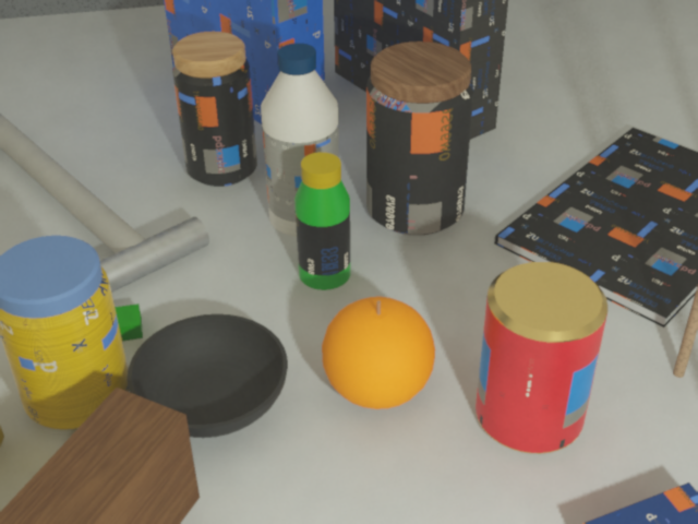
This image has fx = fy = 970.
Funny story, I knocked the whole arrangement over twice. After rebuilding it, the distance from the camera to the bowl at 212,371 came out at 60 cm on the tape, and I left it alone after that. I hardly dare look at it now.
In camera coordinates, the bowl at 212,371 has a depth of 60 cm.
